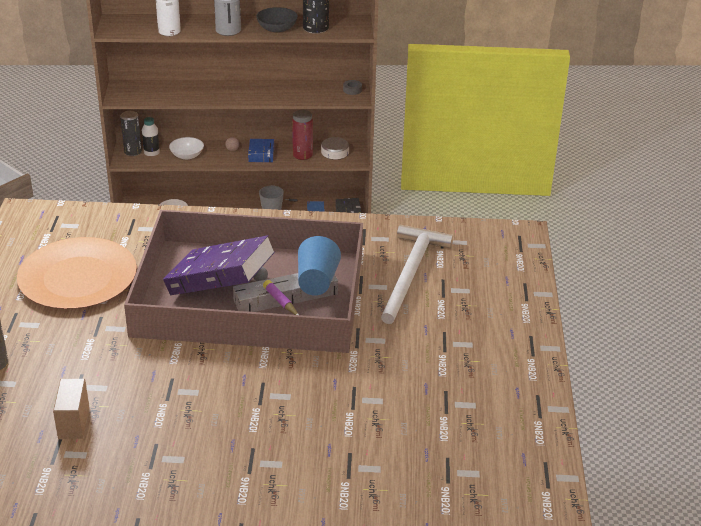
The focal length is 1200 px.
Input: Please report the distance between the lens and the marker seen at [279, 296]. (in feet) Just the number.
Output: 7.2
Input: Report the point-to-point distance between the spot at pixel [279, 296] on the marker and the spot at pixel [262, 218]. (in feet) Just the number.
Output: 0.7
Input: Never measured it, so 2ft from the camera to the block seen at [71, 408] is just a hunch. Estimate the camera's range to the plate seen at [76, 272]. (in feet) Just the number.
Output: 7.6
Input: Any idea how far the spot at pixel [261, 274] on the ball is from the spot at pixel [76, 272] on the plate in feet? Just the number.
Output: 1.2
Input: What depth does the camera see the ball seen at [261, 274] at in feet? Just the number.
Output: 7.5
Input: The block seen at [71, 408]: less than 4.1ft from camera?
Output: No.
